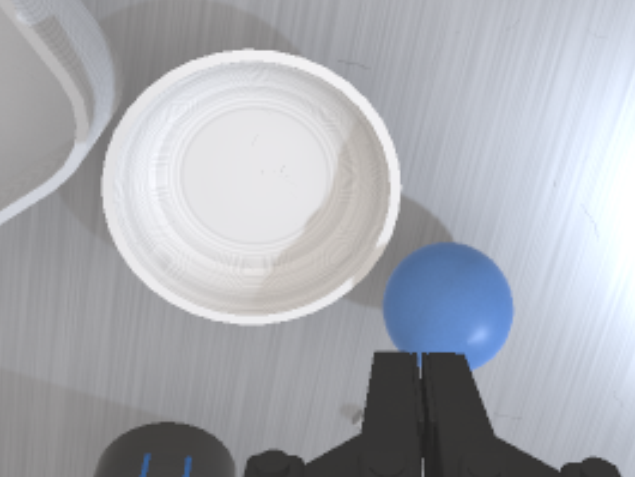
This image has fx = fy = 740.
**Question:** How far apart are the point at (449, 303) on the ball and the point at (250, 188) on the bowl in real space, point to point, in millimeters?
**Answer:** They're about 67 millimetres apart.

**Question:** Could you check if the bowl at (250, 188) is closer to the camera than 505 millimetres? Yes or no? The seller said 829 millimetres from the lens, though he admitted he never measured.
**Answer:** yes

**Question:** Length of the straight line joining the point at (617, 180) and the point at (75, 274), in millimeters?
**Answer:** The distance is about 172 millimetres.

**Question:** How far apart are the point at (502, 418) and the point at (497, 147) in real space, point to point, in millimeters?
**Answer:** ~103 millimetres

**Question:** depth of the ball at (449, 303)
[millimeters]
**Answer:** It's roughly 206 millimetres from the lens.

